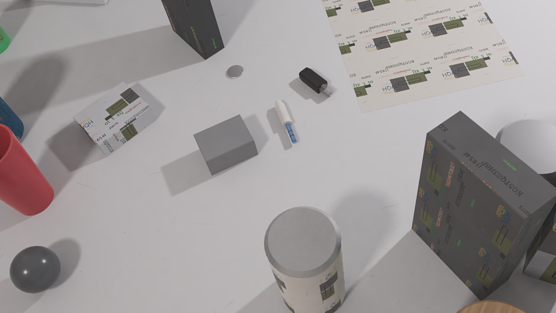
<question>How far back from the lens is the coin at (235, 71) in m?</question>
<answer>It's about 0.728 m away.</answer>
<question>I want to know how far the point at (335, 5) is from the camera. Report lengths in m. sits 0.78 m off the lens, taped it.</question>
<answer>That's 0.78 m.</answer>
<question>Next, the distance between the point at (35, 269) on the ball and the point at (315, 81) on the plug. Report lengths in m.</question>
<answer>It comes to 0.395 m.</answer>
